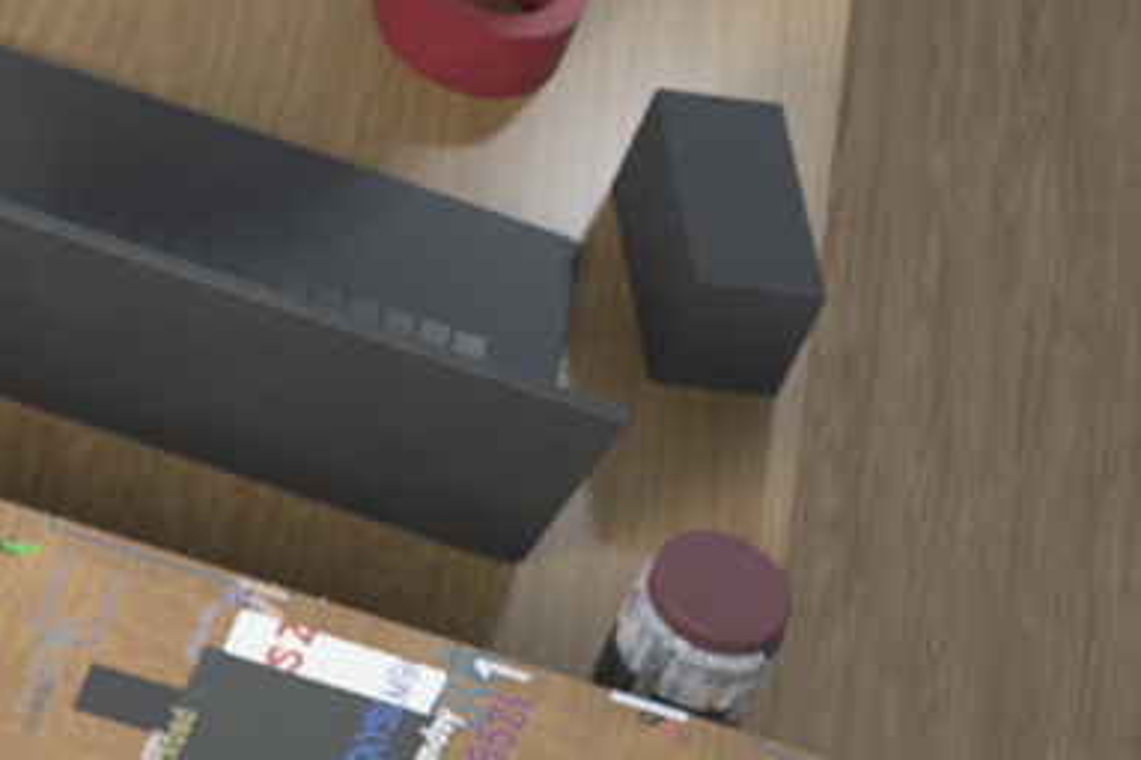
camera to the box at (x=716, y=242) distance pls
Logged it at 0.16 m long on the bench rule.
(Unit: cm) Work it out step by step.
Real size ~ 16.0 cm, as given
Endpoints: (688, 93), (748, 391)
Size in pixels = sqrt((748 - 688)**2 + (391 - 93)**2) = 304 px
Focal length ~ 6630 px
Distance from the camera = focal length * real size / size in pixels = 6630 * 16.0 / 304 = 348.9 cm
